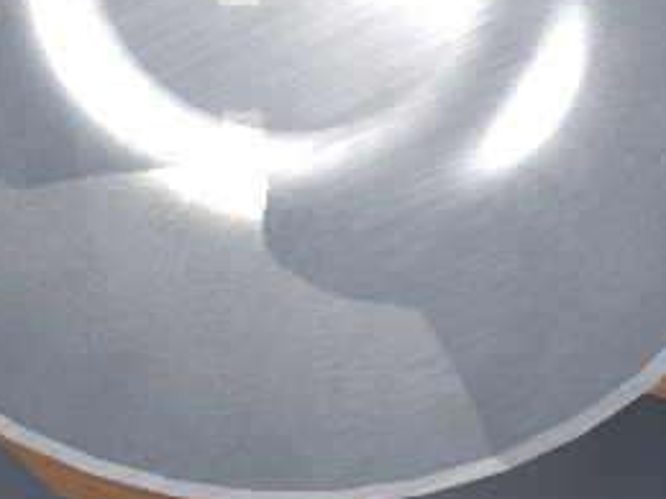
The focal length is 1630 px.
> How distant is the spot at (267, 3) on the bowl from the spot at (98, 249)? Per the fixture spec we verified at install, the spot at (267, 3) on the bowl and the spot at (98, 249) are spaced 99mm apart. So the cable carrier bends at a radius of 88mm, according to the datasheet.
99mm
